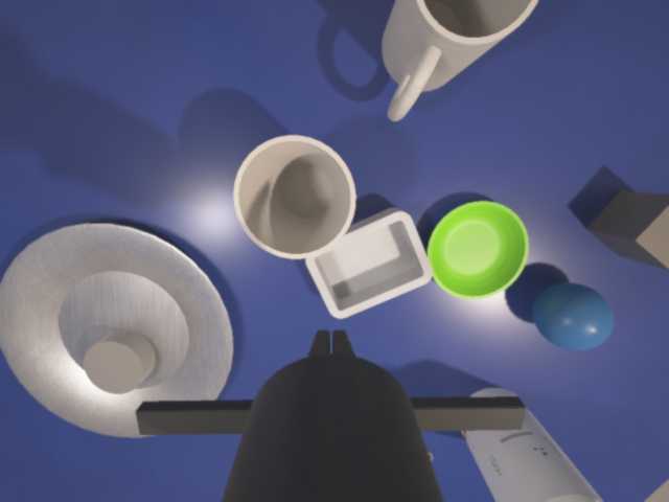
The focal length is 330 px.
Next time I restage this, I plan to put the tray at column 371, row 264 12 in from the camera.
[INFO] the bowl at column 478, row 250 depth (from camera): 11.7 in
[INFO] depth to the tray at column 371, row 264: 11.9 in
